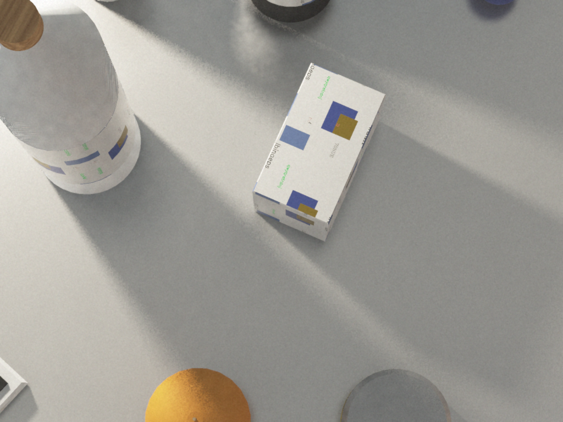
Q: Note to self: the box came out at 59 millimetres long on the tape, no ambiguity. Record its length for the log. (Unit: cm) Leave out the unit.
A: 5.9
